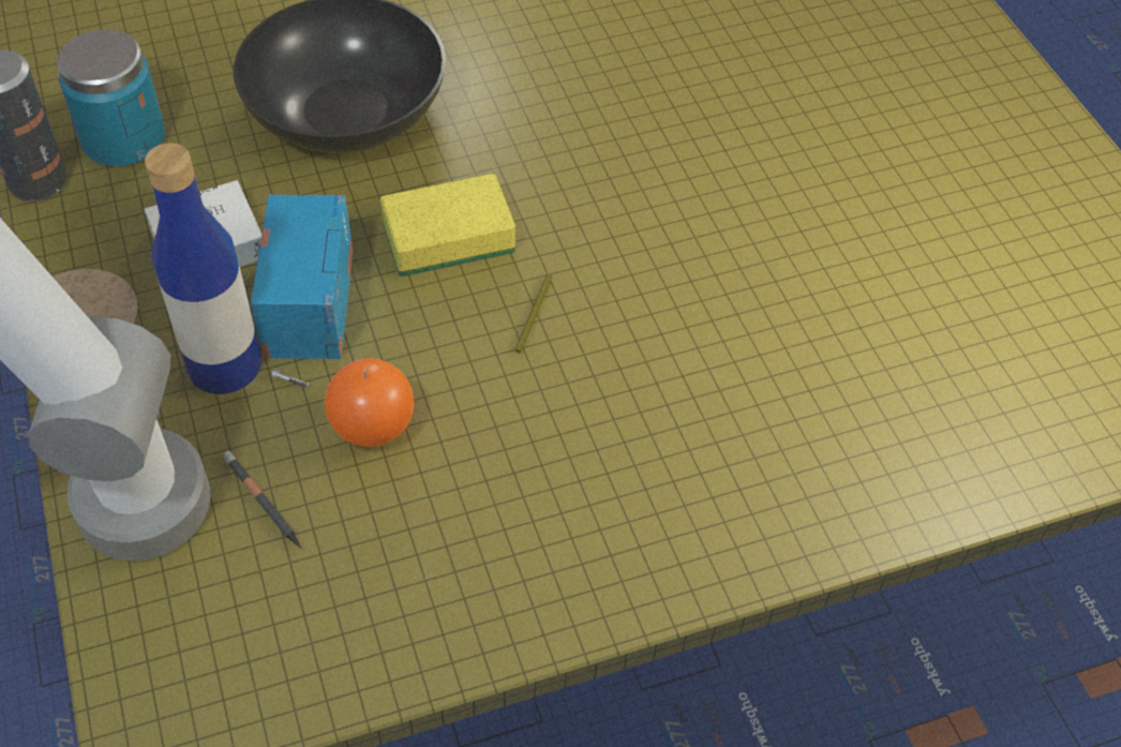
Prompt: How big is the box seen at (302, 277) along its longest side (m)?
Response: 0.133 m

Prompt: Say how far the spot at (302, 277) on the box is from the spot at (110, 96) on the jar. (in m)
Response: 0.264 m

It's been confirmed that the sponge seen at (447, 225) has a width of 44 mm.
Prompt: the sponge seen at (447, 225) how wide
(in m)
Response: 0.044 m

